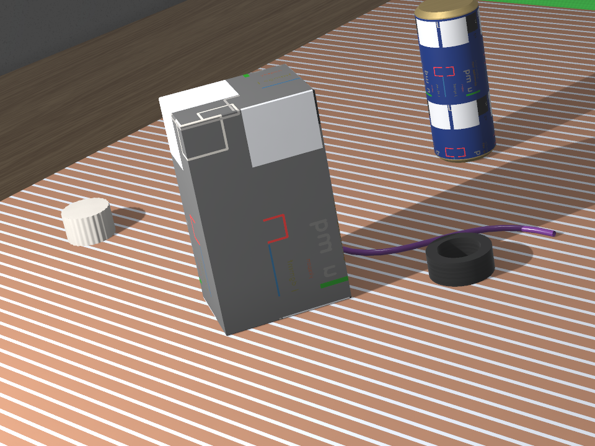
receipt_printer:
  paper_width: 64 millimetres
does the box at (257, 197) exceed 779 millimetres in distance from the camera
Yep.
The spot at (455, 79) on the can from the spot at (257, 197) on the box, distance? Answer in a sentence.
Measured in 3D, the distance from the spot at (455, 79) on the can to the spot at (257, 197) on the box is 274 millimetres.
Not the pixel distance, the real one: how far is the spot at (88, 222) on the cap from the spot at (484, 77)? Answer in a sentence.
The vector from the spot at (88, 222) on the cap to the spot at (484, 77) has a length of 350 millimetres.
